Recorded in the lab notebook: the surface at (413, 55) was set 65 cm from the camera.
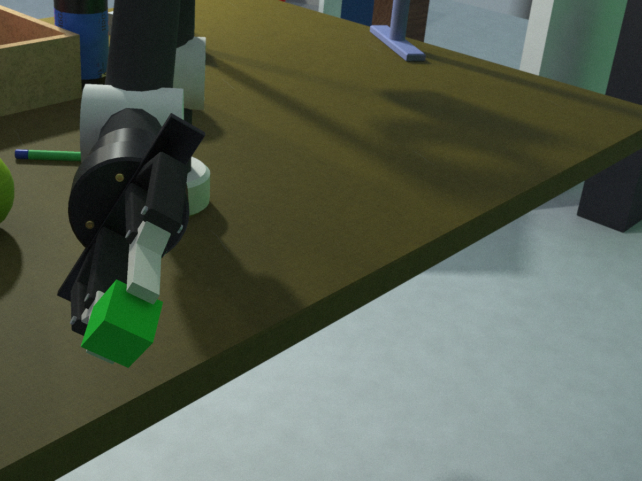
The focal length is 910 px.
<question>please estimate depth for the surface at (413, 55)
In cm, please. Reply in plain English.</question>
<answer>Seen from the camera, the surface at (413, 55) lies at a depth of 65 cm.</answer>
